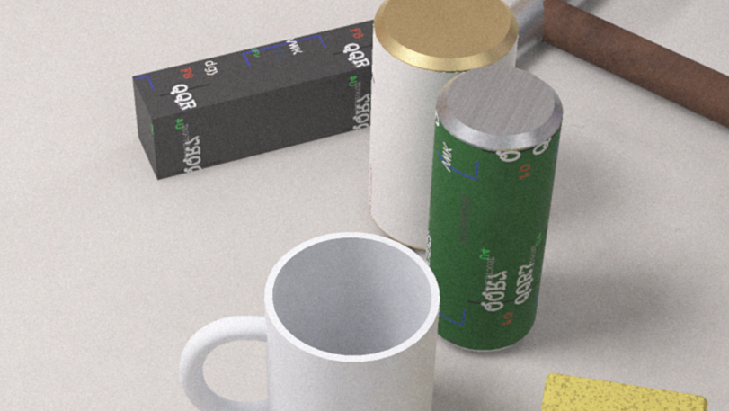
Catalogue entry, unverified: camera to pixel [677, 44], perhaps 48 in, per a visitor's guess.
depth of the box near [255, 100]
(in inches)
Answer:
Approx. 33 in
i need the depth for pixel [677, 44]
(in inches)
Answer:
Approx. 37 in
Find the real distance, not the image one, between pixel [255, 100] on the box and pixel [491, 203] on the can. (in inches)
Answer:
Approx. 7 in
